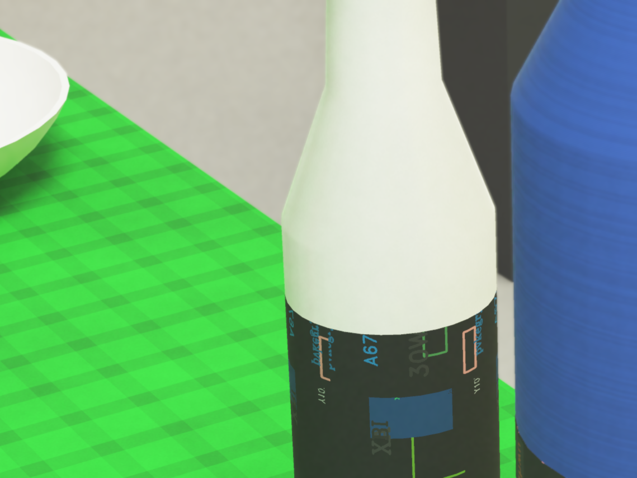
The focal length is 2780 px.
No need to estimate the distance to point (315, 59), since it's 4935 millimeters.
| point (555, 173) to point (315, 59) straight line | 4211 millimeters |
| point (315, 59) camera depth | 4935 millimeters |
